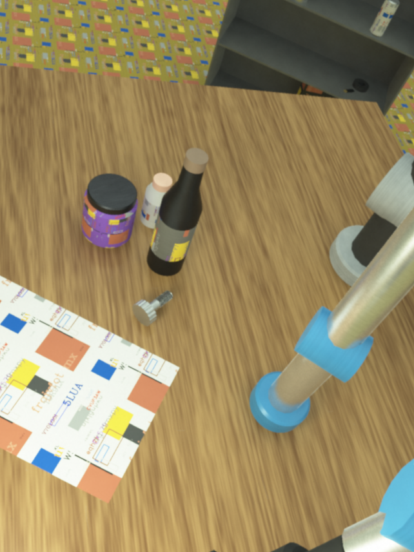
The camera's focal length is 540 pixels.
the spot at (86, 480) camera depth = 0.66 m
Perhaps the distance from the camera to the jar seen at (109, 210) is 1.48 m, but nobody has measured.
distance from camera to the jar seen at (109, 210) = 0.8 m
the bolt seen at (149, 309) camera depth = 0.78 m
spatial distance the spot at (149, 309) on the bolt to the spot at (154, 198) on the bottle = 0.19 m
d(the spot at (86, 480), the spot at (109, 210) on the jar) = 0.38 m
